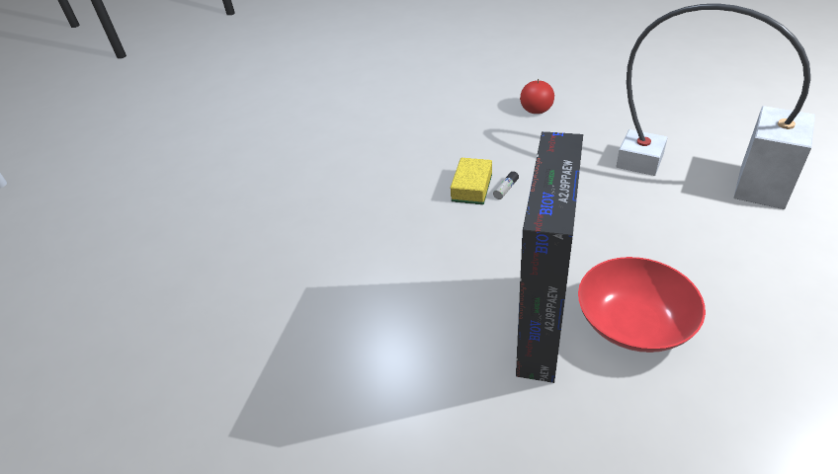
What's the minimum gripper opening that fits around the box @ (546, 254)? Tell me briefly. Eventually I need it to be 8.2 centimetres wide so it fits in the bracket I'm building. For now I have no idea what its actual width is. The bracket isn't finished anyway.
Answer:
5.4 centimetres or so.
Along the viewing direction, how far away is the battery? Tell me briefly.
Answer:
114.8 centimetres, roughly.
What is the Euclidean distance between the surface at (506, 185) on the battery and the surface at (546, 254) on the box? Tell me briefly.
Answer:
About 48.8 centimetres apart.
